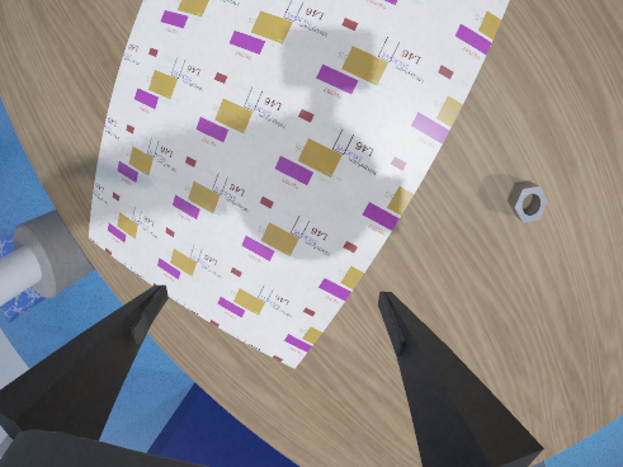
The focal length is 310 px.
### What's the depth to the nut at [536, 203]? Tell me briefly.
Roughly 146 mm from the viewpoint.

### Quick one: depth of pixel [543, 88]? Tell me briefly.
Roughly 126 mm.

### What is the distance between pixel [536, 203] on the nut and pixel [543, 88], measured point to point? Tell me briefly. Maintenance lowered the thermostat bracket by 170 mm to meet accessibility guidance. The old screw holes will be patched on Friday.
Around 65 mm, point to point.

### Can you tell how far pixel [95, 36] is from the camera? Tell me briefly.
160 mm.

